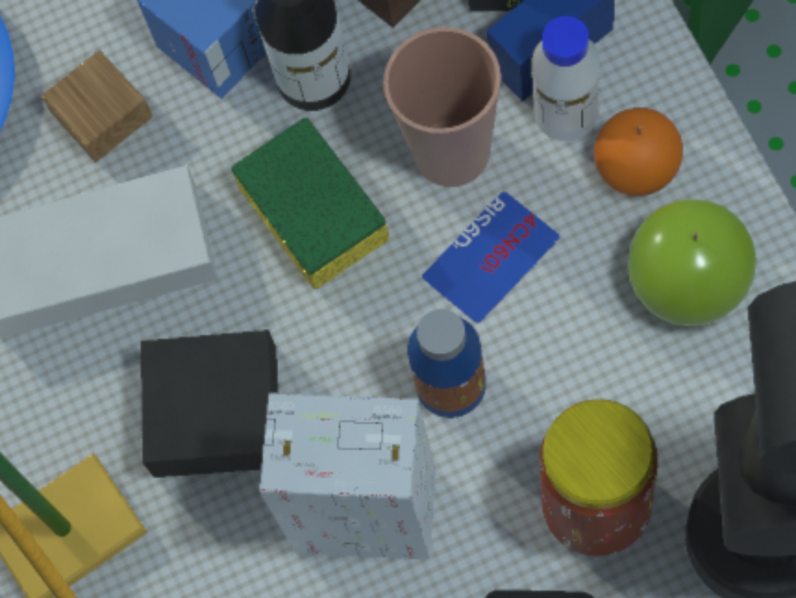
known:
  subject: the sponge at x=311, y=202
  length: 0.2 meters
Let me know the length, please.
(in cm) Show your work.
True size ≈ 20.0 cm (your figure)
No estimate is needed, so the answer is 20.0 cm.
